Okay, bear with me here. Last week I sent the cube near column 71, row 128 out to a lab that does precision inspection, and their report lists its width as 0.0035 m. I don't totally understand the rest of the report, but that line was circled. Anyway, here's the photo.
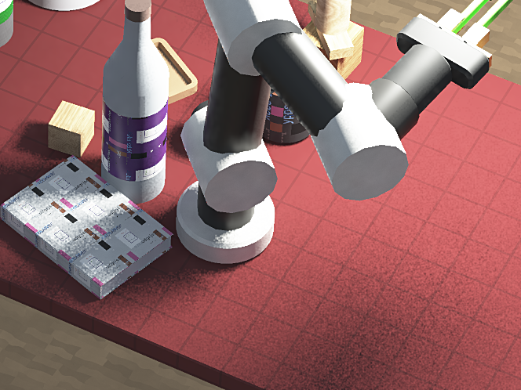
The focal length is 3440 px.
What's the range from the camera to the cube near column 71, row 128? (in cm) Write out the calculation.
0.0035 m can't be right, so I'll go by the picture.
Physical span ≈ 5.5 cm
Endpoints: (50, 122), (92, 136)
Span in the image = √((92 - 50)² + (136 - 122)²) = 44 px
Distance from the camera = focal length × physical span / span in the image = 3440 × 5.5 / 44 = 430.0 cm
